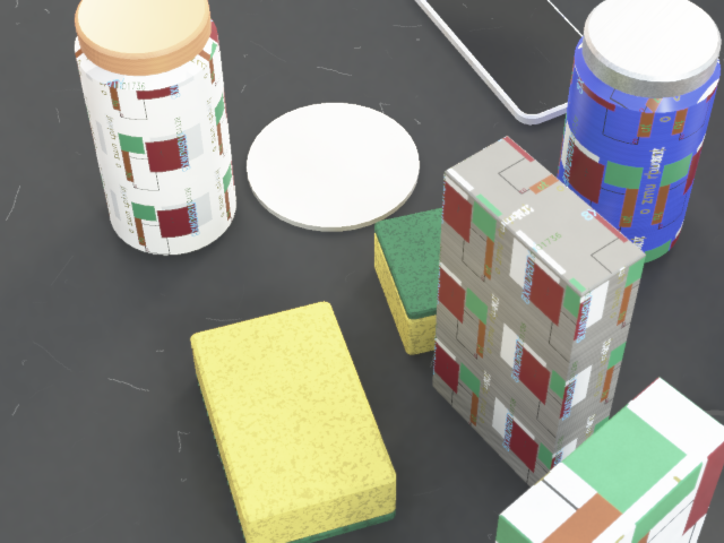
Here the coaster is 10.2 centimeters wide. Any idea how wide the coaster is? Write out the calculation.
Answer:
Real size = 10.2 cm (given)
So the width is 10.2 cm.
